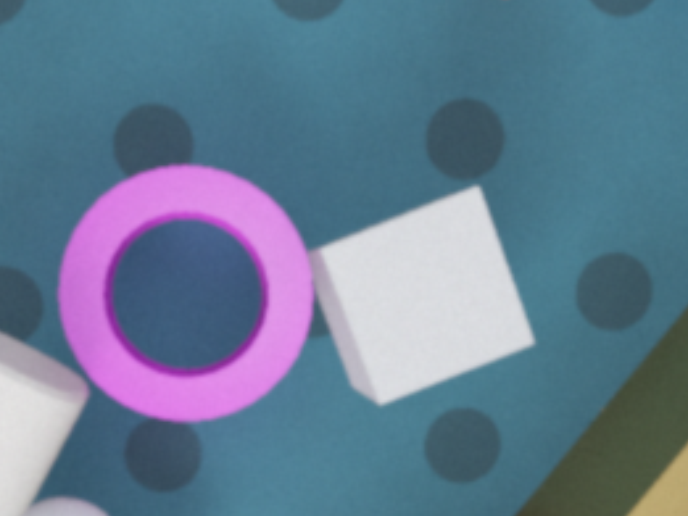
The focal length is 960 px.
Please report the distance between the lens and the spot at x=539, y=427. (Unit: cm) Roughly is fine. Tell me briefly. The depth at the spot at x=539, y=427 is 21 cm.
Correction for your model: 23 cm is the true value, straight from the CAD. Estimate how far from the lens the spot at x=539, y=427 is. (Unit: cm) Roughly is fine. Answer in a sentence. In camera coordinates, the spot at x=539, y=427 has a depth of 23 cm.
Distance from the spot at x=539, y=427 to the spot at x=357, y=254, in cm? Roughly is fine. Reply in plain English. Straight-line distance, the spot at x=357, y=254 to the spot at x=539, y=427: 7 cm.
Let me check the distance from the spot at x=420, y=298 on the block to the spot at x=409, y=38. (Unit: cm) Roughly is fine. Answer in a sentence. The vector from the spot at x=420, y=298 on the block to the spot at x=409, y=38 has a length of 7 cm.
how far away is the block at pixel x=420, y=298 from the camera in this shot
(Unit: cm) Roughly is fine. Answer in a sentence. The distance from the camera to the block at pixel x=420, y=298 is 19 cm.
